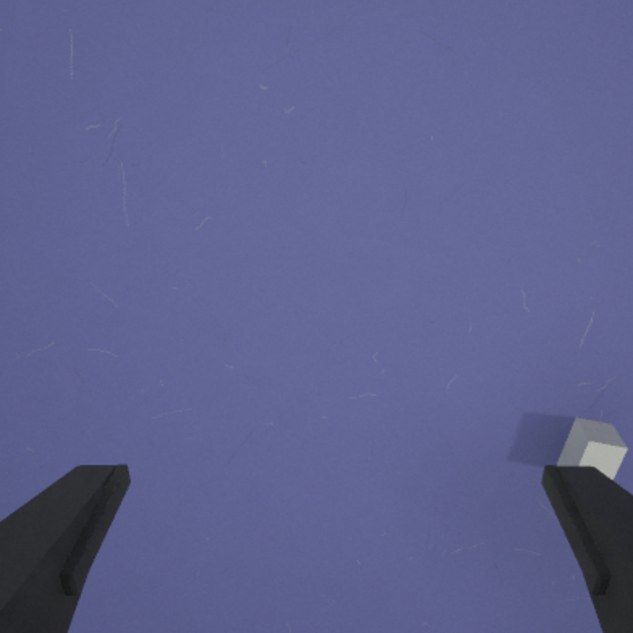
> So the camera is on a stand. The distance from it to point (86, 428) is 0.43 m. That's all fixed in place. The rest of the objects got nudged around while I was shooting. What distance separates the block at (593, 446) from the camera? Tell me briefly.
0.356 m from the camera.
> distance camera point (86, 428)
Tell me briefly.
0.43 m from the camera.
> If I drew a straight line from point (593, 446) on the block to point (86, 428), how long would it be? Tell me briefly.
Straight line: 0.356 m.
